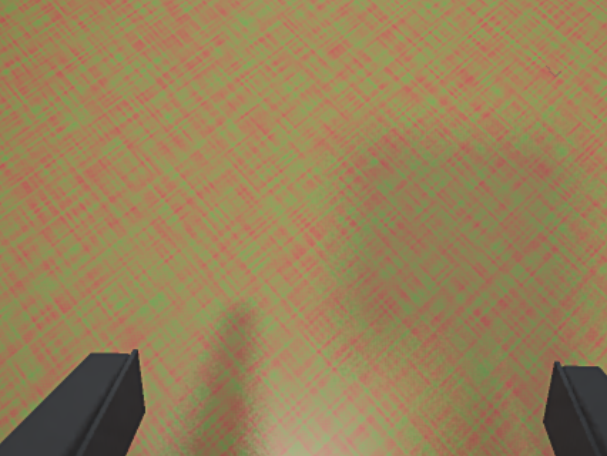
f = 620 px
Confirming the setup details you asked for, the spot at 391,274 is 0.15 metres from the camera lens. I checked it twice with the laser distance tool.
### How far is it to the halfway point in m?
0.075 metres.

